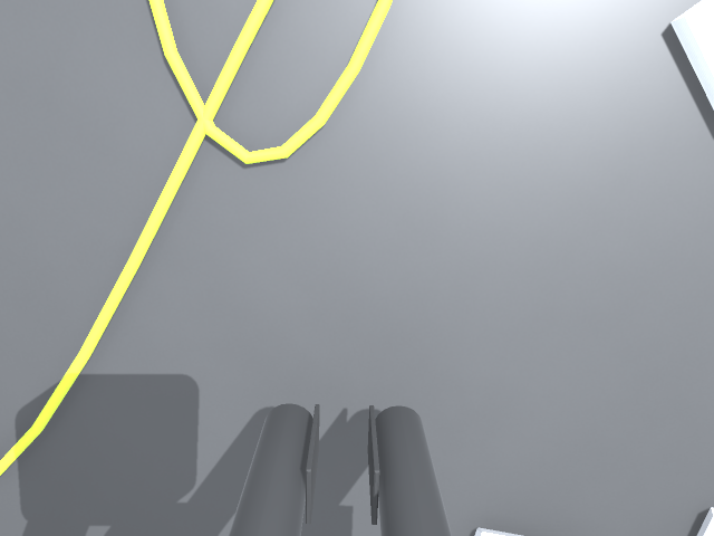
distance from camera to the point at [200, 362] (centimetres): 12.8
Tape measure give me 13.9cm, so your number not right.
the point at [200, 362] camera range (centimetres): 13.9
